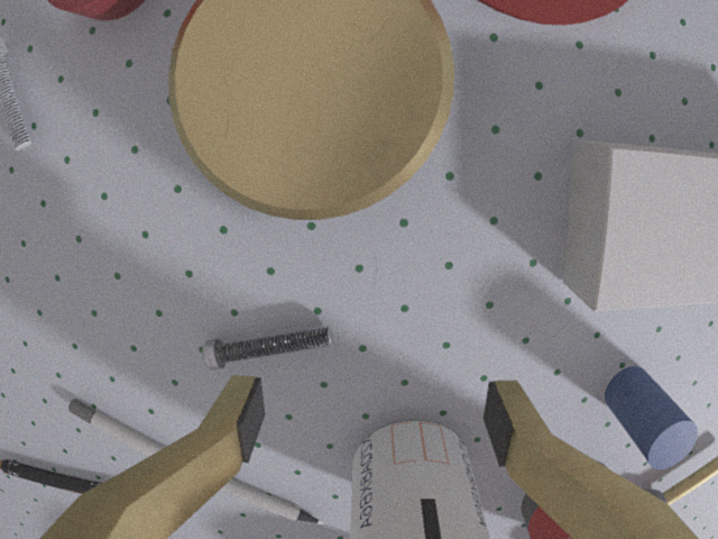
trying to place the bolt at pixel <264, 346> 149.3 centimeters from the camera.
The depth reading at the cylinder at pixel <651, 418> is 15.6 centimeters.
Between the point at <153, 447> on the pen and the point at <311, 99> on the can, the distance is 17.7 centimeters.
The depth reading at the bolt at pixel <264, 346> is 17.6 centimeters.
